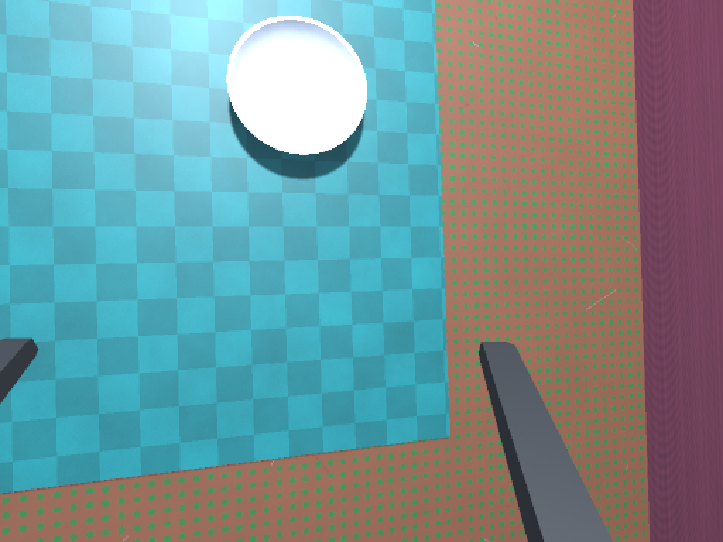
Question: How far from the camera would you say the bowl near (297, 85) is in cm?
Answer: 32.5 centimetres

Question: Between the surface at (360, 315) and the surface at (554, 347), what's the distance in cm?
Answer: 16.4 centimetres

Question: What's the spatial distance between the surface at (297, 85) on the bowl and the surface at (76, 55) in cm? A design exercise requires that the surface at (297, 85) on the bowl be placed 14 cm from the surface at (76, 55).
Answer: 13.8 centimetres

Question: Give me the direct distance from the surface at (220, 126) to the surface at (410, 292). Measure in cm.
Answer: 17.6 centimetres

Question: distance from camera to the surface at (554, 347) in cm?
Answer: 37.8 centimetres

